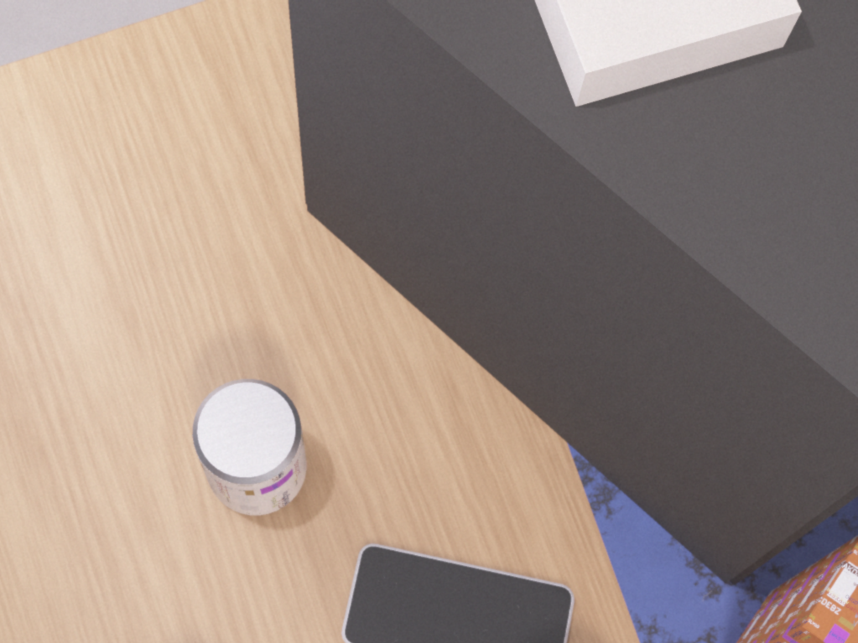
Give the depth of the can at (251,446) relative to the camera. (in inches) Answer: 42.3
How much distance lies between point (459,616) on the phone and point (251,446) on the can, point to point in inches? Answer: 8
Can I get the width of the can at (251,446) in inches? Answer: 2.8
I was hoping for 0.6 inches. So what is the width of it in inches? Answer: 2.8
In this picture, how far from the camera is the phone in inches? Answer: 45
